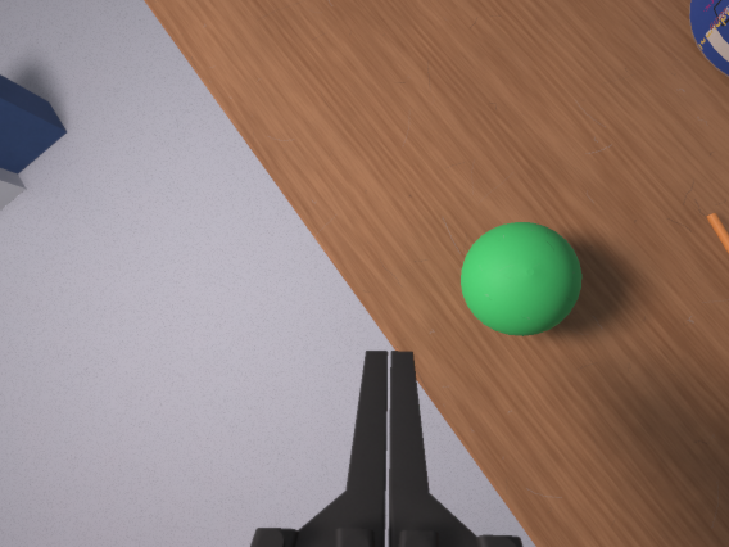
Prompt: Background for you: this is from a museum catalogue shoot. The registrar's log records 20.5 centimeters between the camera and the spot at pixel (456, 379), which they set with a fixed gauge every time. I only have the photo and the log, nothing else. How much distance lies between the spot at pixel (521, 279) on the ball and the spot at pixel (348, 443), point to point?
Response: About 106.8 centimeters.

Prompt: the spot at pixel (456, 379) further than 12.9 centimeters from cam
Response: Yes.

